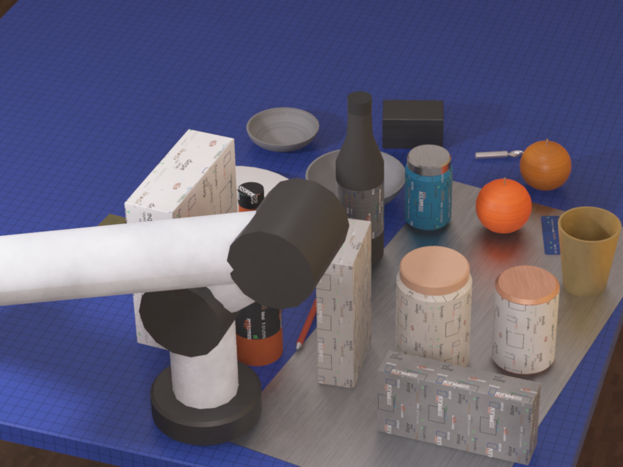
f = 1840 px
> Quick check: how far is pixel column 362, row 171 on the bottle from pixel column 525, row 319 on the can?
around 29cm
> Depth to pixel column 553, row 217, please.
around 241cm
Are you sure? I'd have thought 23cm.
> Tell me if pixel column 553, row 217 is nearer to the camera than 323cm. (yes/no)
yes
